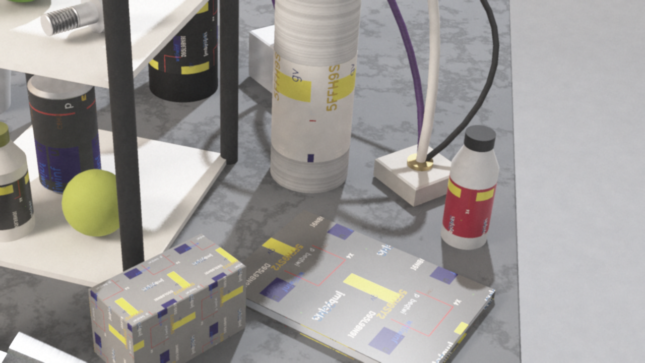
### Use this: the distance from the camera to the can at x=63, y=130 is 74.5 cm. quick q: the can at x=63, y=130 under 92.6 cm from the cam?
Yes.

